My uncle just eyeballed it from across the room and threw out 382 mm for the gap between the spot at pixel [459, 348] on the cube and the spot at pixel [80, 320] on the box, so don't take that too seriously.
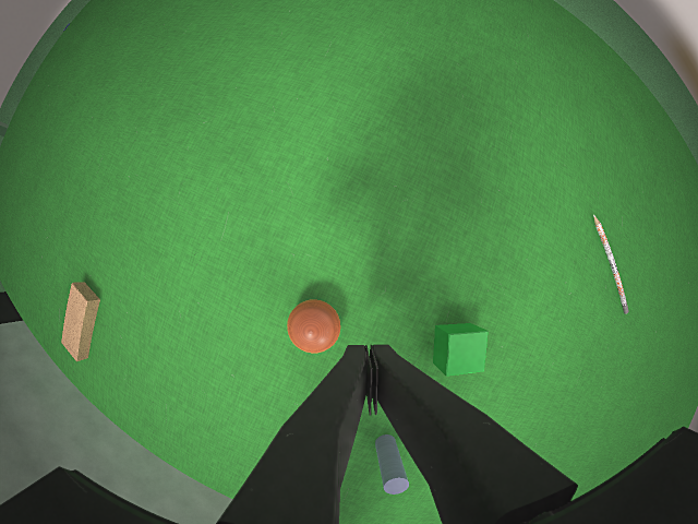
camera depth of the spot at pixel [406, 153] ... 212 mm
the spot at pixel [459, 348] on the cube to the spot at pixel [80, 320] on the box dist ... 353 mm
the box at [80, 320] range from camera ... 180 mm
